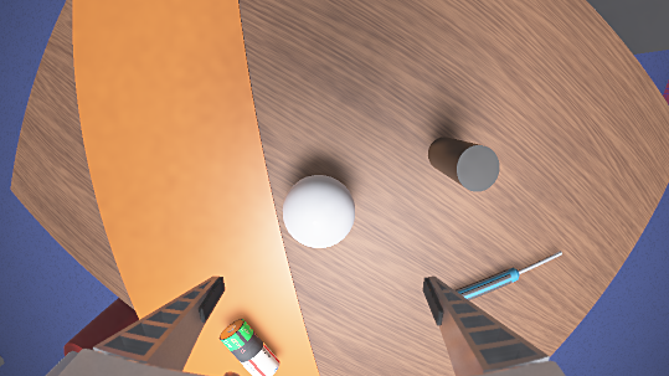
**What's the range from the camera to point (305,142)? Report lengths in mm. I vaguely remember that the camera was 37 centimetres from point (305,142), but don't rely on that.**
272

